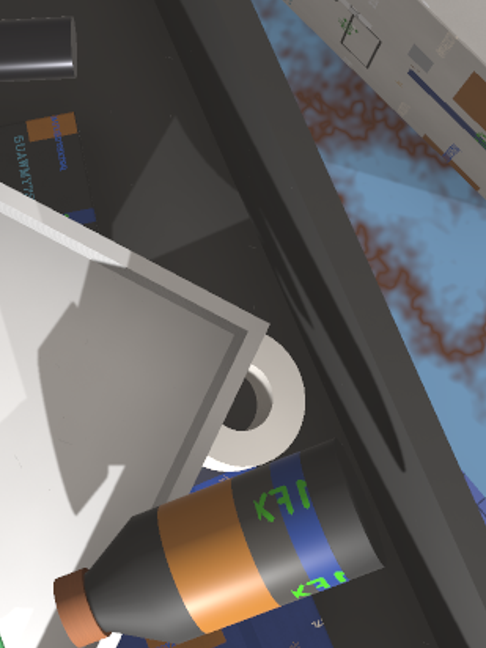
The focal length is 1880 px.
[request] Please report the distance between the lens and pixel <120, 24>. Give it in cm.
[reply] 96.5
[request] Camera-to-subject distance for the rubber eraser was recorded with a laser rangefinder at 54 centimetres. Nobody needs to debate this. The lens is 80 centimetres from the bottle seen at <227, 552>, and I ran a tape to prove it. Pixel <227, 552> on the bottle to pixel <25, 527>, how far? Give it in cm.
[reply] 12
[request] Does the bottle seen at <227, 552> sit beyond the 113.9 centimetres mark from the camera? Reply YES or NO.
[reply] NO
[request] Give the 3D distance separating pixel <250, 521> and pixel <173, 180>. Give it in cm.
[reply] 27.8
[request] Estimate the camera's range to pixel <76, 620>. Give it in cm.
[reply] 82.3
